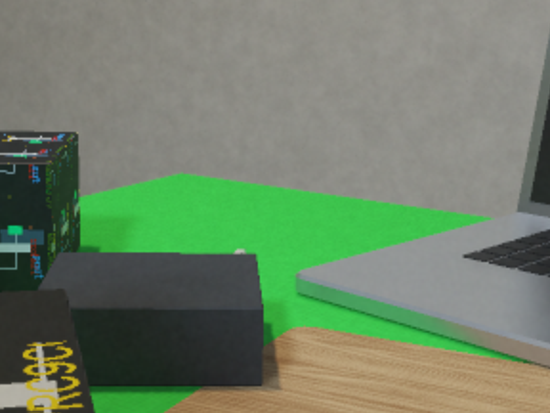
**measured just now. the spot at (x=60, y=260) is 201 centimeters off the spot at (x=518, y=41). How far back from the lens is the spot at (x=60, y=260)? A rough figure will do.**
39 centimeters.

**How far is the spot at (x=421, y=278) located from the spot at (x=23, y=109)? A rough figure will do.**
267 centimeters.

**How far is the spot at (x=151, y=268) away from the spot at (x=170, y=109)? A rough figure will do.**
239 centimeters.

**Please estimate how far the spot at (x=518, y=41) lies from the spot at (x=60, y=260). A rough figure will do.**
201 centimeters.

